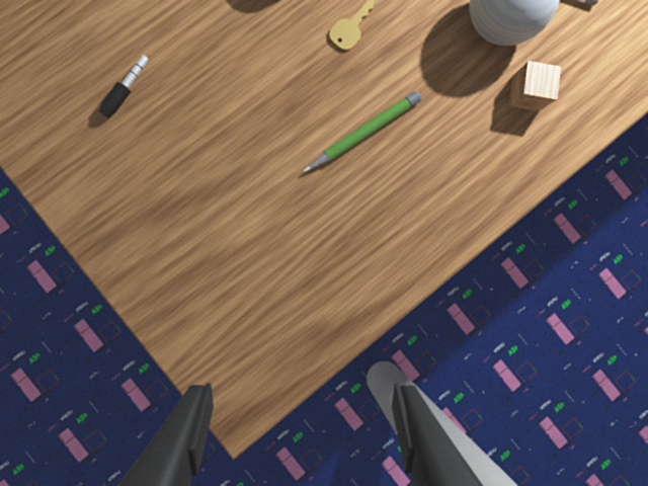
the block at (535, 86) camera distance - 37 centimeters
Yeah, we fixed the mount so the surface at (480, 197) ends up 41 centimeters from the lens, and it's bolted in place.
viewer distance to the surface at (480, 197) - 41 centimeters
